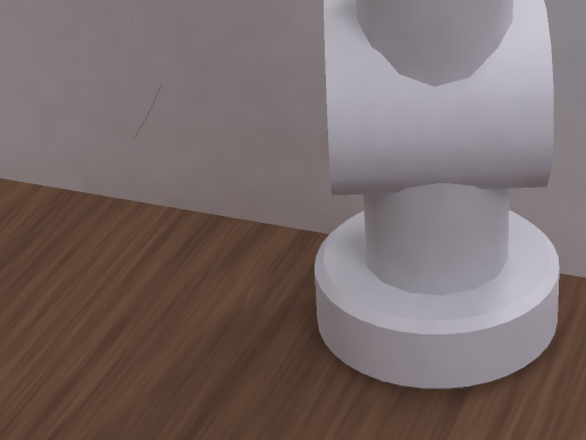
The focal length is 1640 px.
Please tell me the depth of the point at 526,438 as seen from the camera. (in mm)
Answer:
about 644 mm
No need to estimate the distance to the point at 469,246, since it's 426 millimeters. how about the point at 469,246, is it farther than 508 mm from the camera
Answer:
no
